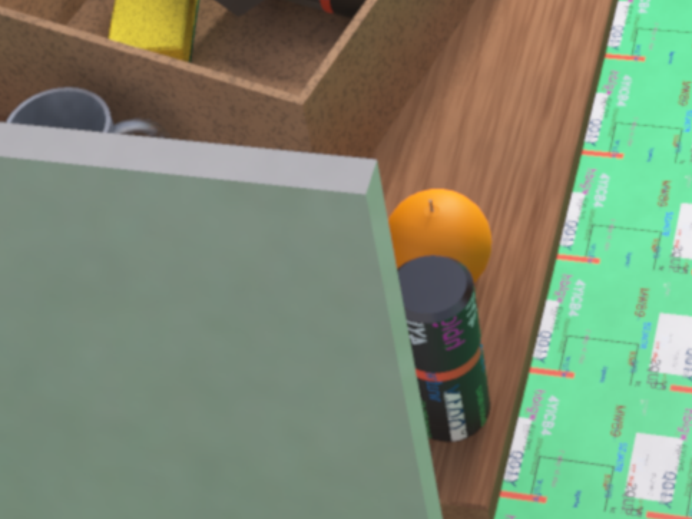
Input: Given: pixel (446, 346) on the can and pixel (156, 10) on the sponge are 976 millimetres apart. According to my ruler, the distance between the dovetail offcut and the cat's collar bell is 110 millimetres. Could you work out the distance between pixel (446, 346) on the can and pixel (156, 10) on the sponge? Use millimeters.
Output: 976 millimetres
